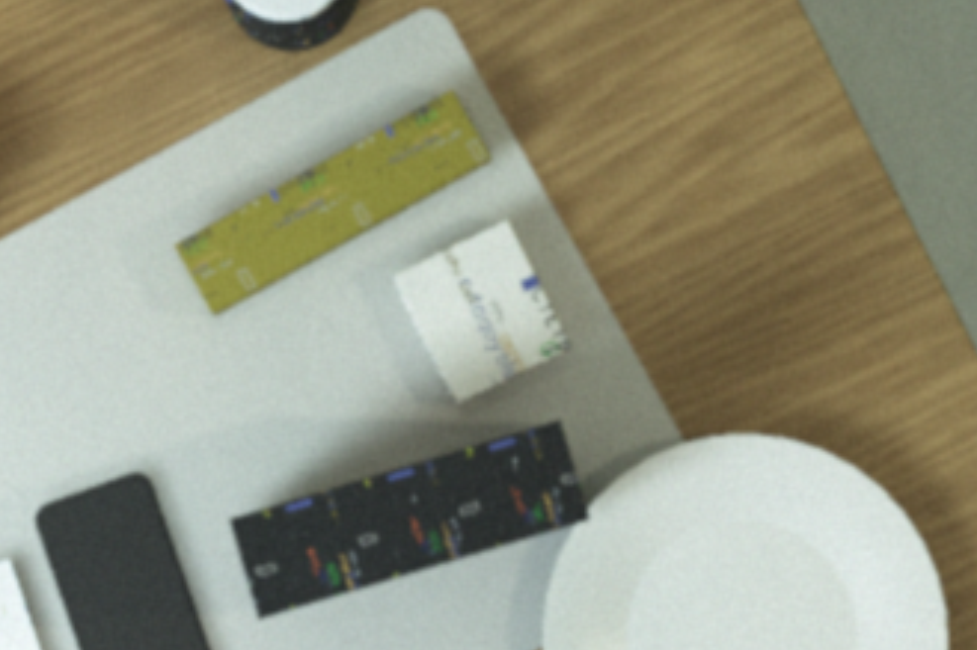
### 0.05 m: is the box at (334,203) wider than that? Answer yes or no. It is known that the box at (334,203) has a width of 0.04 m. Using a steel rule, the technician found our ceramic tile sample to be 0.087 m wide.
no

